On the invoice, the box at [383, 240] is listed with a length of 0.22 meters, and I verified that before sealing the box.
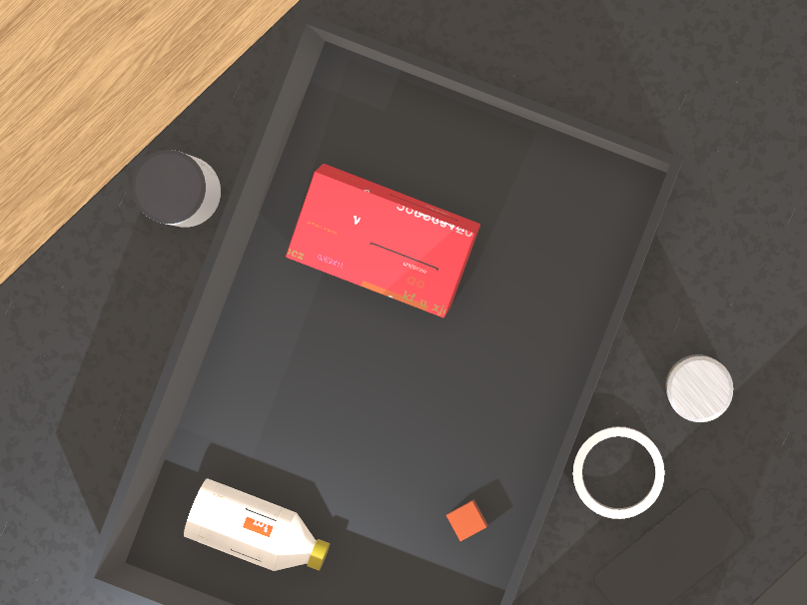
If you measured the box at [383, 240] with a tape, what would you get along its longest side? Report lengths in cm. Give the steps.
Physical span: about 22.0 cm (as stated)
No estimate is needed, so the answer is 22.0 cm.
